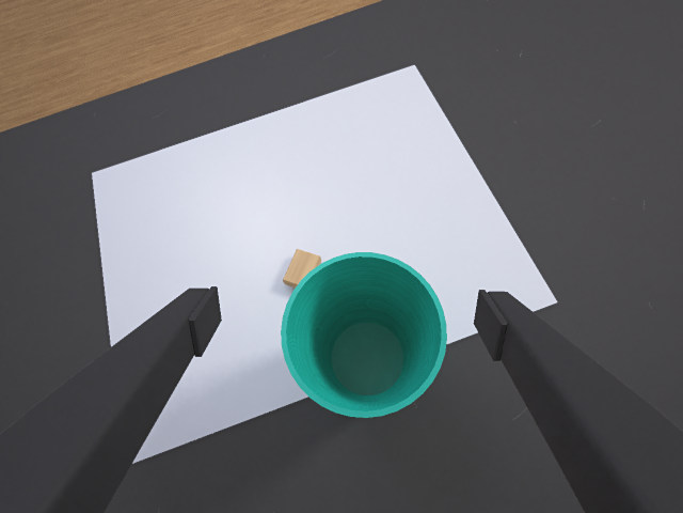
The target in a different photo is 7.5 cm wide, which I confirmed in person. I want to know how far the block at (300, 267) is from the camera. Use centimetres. 34.1 cm
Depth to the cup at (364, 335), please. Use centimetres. 32.3 cm
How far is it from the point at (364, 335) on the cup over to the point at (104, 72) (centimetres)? 195.4 cm
